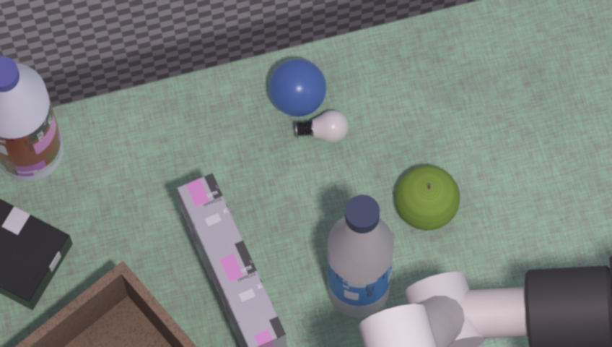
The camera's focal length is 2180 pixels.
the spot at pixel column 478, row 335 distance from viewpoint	1.81 m.
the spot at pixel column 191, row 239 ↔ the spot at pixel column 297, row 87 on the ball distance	0.18 m.
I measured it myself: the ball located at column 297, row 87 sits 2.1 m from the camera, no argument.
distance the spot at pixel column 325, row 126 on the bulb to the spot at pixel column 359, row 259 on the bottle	0.22 m.
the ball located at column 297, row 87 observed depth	2.1 m.
